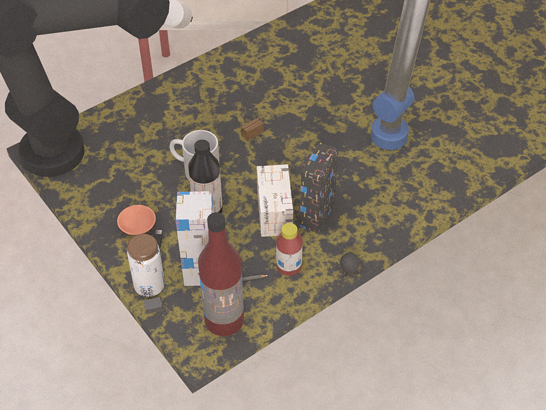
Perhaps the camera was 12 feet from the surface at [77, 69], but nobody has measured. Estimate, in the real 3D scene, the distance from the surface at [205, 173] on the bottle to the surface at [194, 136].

0.6 feet

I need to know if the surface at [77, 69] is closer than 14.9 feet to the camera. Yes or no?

yes

